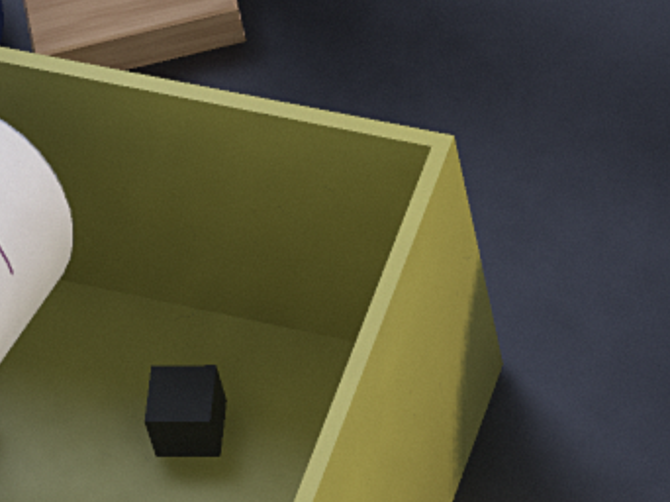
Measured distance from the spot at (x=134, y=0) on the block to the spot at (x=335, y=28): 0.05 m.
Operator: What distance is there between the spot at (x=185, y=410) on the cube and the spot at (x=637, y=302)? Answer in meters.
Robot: 0.11 m.
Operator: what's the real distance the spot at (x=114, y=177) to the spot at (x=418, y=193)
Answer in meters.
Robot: 0.09 m.
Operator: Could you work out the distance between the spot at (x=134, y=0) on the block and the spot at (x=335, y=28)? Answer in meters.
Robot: 0.05 m.
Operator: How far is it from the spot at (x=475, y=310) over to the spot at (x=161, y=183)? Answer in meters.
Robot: 0.08 m.
